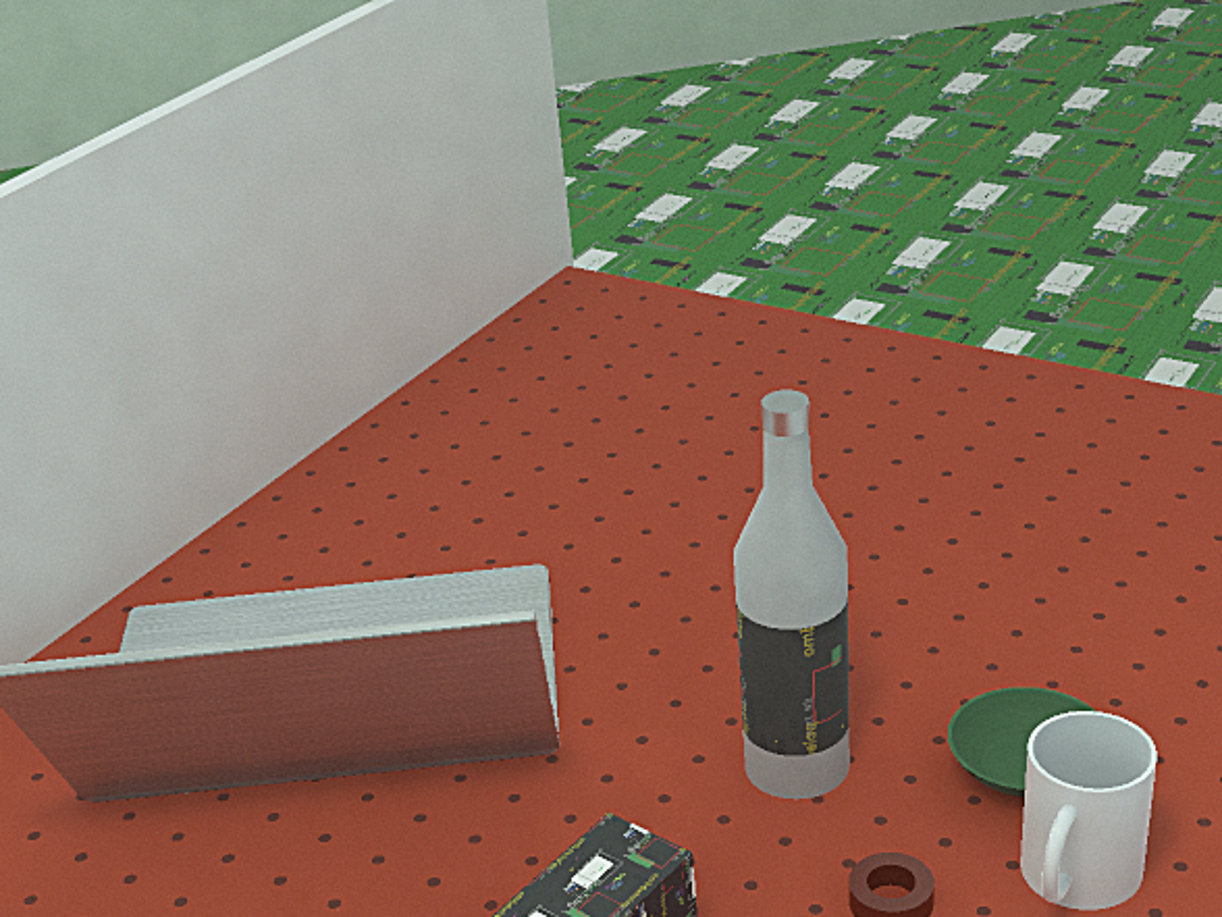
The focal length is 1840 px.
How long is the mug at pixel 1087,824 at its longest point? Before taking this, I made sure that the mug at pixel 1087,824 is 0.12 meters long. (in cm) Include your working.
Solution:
Physical size ≈ 12.0 cm (given)
No estimate is needed, so the answer is 12.0 cm.
